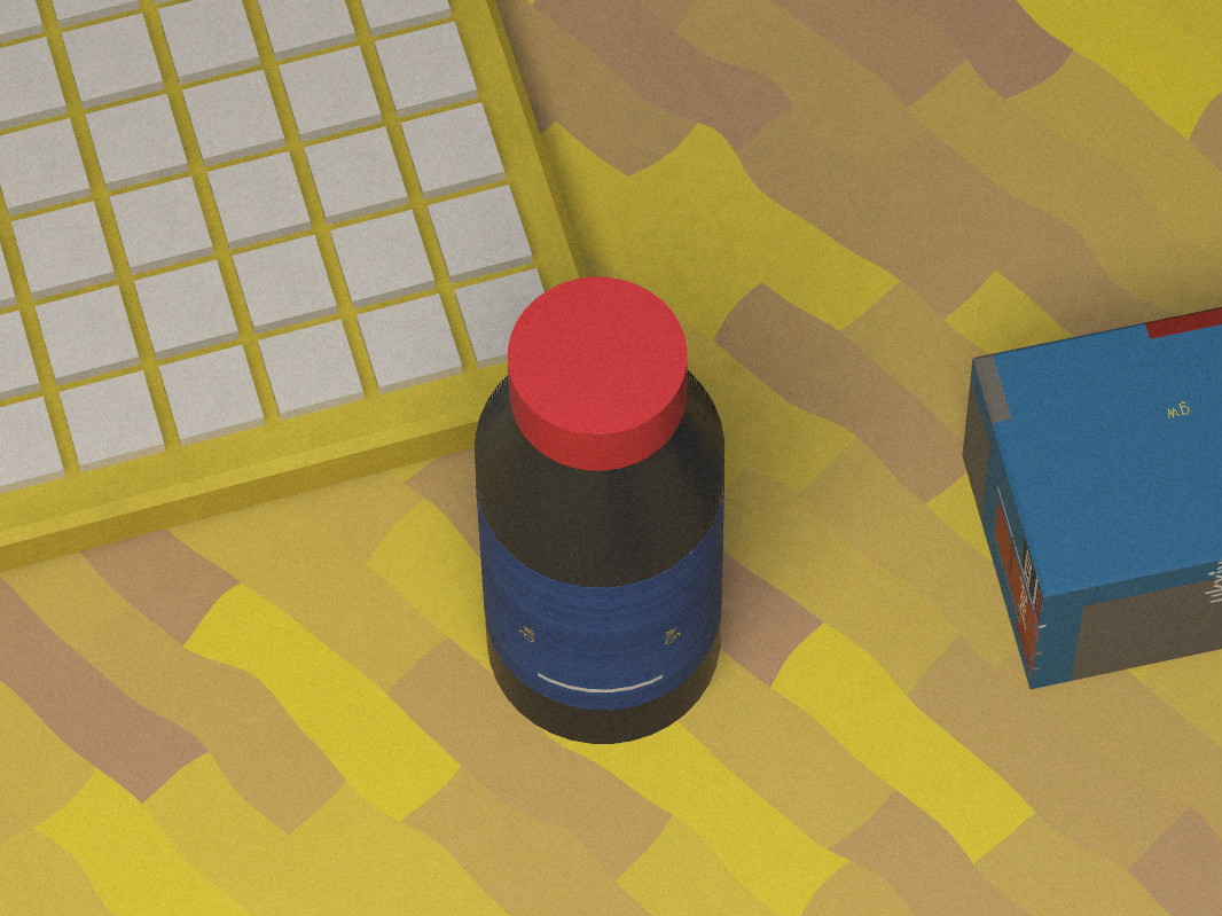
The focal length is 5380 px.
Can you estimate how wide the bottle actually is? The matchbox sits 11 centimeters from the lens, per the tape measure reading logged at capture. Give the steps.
Distance from the camera ≈ 92.7 cm
Endpoints: (477, 510), (723, 510)
Apparent size = 723 - 477 = 246 px
Physical size = distance from the camera * apparent size / focal length = 92.7 * 246 / 5380 = 4.2 cm
